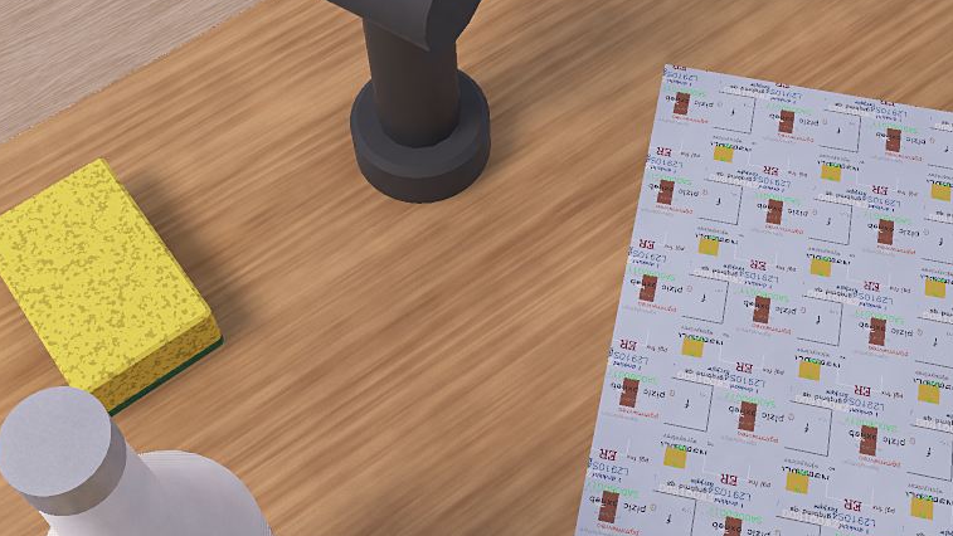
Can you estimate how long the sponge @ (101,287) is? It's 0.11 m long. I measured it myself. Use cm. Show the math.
Actual size = 11.0 cm (from the question)
No estimate is needed, so the answer is 11.0 cm.
